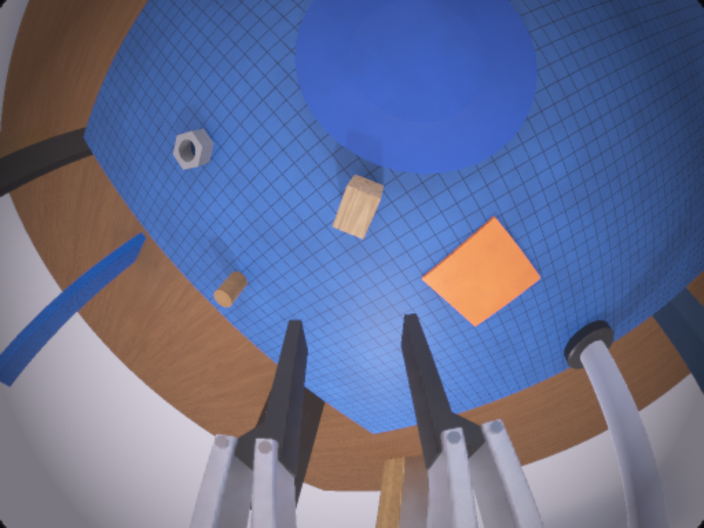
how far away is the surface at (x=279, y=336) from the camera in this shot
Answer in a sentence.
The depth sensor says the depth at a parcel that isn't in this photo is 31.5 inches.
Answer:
Along the camera's viewing axis, the surface at (x=279, y=336) is 14.7 inches out.
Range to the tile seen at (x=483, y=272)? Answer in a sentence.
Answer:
The scene depth at the tile seen at (x=483, y=272) is 10.4 inches.
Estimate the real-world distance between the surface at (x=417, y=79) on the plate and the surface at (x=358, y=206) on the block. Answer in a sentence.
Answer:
A straight line from the surface at (x=417, y=79) on the plate to the surface at (x=358, y=206) on the block would be 4.8 inches long.
